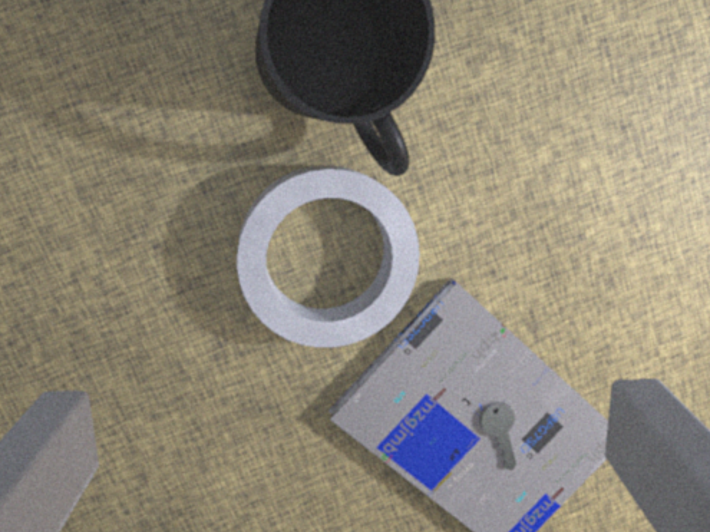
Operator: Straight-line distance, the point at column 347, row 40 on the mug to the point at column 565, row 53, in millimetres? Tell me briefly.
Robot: Roughly 139 mm.
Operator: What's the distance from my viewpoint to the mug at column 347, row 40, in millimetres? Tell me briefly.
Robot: That's 349 mm.
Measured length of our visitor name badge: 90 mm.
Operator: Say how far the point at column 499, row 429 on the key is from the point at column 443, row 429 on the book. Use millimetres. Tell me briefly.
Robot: 38 mm or so.
